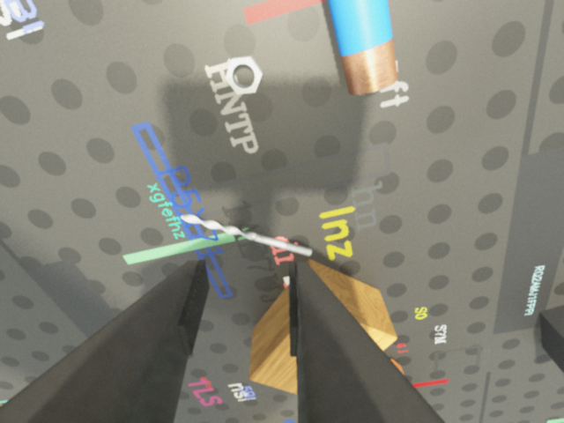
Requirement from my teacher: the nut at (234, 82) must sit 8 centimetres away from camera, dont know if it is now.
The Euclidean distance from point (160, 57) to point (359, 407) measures 10 centimetres.
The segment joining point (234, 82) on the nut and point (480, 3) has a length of 7 centimetres.
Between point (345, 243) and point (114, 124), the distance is 10 centimetres.
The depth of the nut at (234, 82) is 9 centimetres.
